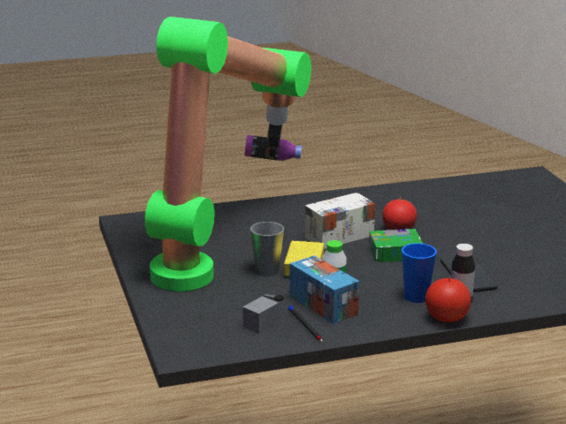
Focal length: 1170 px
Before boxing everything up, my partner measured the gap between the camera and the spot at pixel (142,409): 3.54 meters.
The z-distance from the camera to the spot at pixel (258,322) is 2.23 meters.
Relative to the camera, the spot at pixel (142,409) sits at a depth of 3.54 meters.
